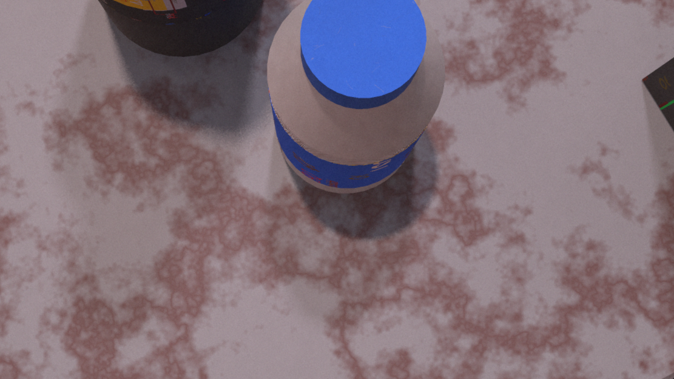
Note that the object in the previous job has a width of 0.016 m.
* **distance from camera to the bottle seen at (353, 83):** 0.236 m
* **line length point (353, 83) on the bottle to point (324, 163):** 0.054 m
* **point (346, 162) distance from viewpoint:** 0.276 m
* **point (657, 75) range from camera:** 0.341 m
